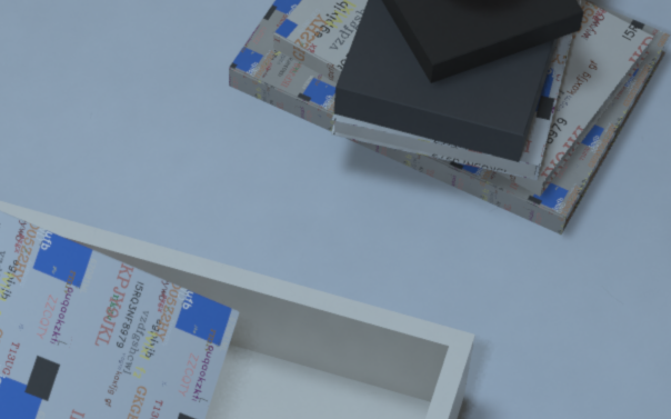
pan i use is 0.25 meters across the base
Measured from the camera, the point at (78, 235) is 1.45 meters away.
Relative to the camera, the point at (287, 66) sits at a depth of 1.6 meters.
